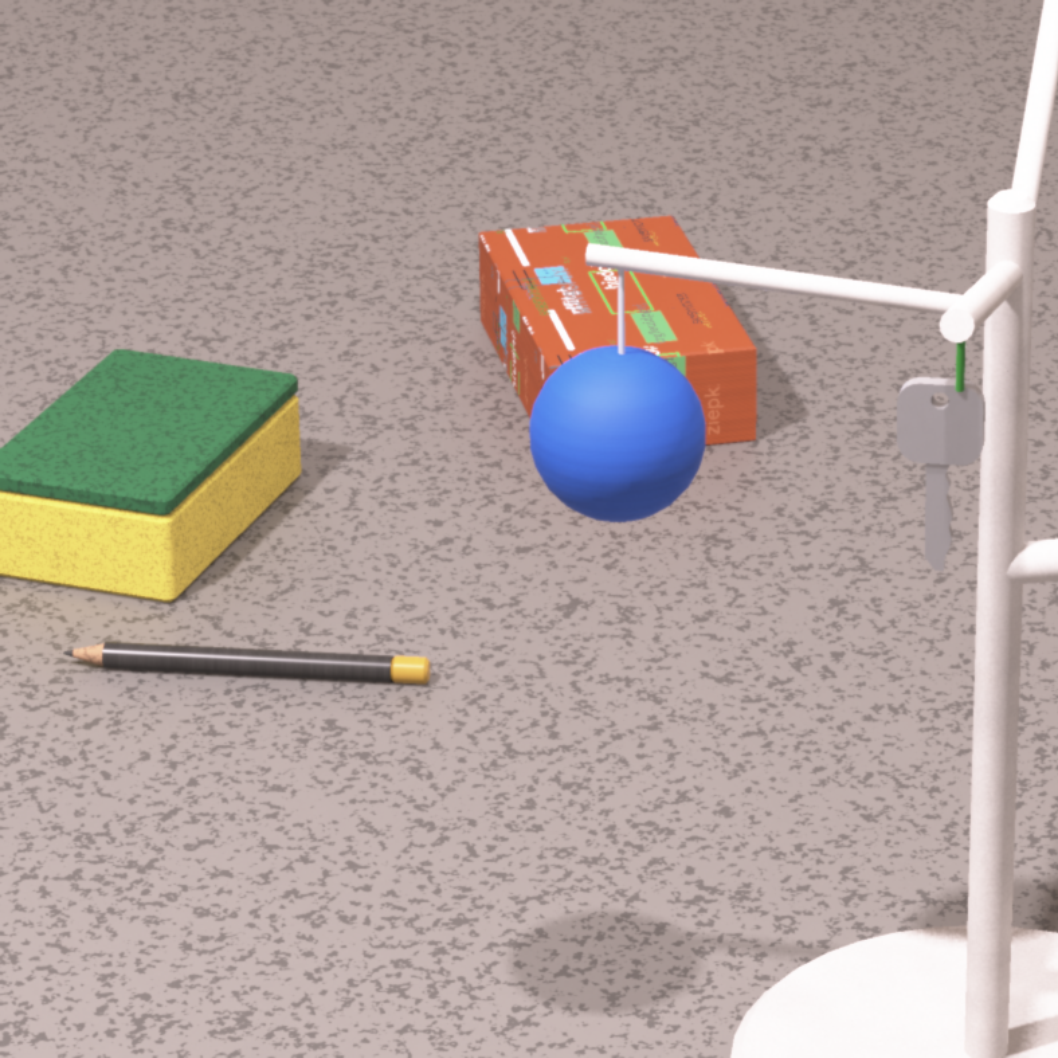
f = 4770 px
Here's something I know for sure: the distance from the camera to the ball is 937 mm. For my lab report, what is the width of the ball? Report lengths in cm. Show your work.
Depth = 93.7 cm (as stated)
Opposite edges: (531, 434), (705, 434)
Apparent span = 705 - 531 = 174 px
Real span = depth * apparent span / focal length = 93.7 * 174 / 4770 = 3.4 cm
